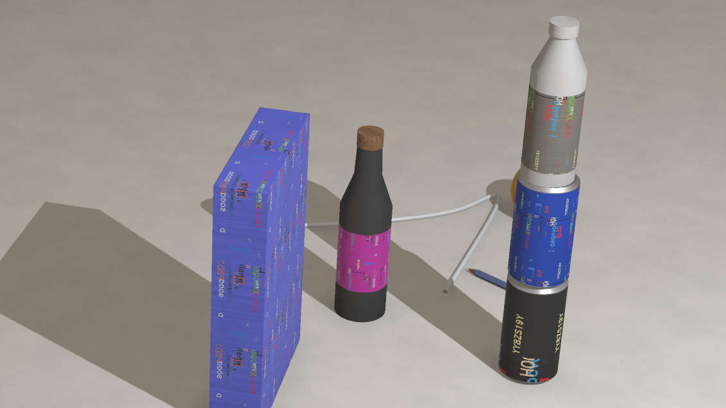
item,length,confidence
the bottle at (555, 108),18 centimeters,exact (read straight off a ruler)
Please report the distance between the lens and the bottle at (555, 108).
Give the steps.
Real size ≈ 18.0 cm (your figure)
Edge pixels: (545, 187), (565, 16)
Apparent size = √((565 - 545)² + (187 - 16)²) = 172 px
Focal length ≈ 1780 px
Distance from the camera = focal length × real size / apparent size = 1780 × 18.0 / 172 = 186.3 cm
